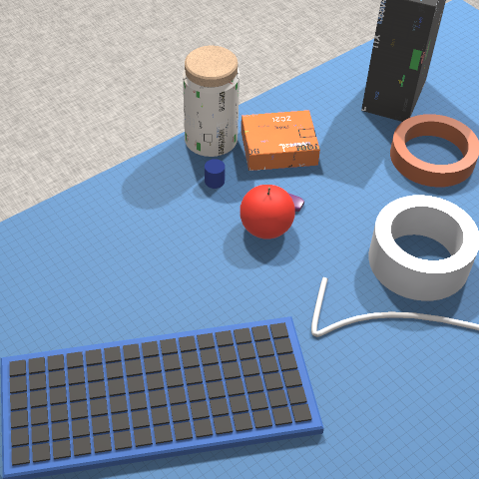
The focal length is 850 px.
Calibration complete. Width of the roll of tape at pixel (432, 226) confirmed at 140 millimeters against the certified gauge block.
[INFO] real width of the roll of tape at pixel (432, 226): 140 millimeters.
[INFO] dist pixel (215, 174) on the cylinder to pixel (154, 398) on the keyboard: 400 millimeters.
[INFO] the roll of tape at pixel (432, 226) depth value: 1258 millimeters.
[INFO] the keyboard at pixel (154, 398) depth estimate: 1088 millimeters.
